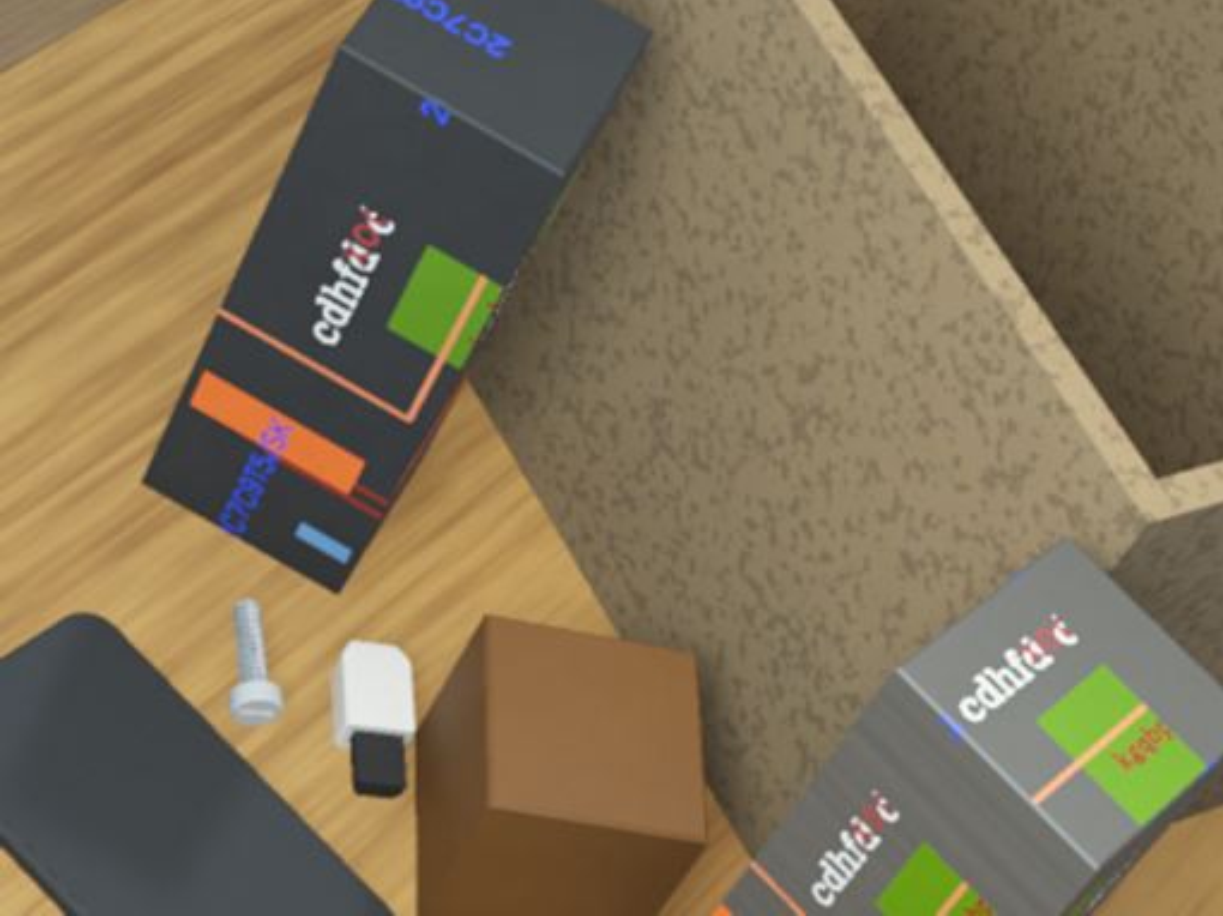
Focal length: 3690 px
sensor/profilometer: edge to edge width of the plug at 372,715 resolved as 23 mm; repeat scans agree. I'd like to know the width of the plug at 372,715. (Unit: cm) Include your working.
True size ≈ 2.3 cm (given)
Answer: 2.3 cm
